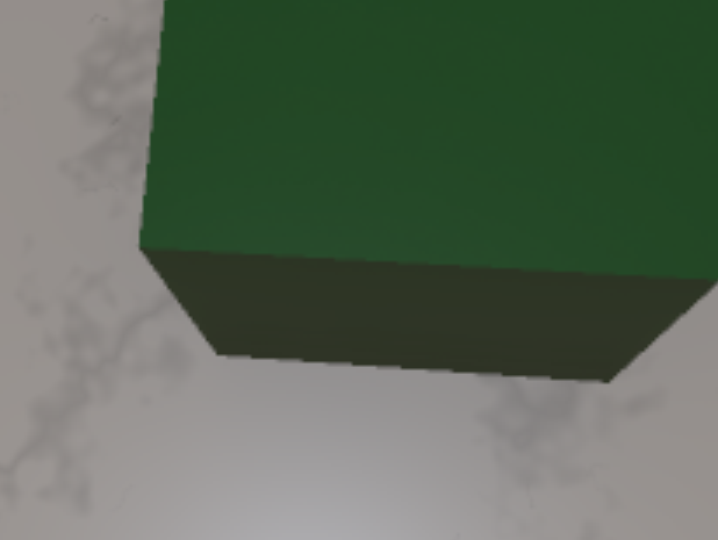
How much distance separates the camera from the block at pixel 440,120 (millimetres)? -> 128 mm
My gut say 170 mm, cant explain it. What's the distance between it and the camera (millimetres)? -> 128 mm
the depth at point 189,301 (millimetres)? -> 149 mm
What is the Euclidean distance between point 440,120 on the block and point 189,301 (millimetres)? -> 39 mm
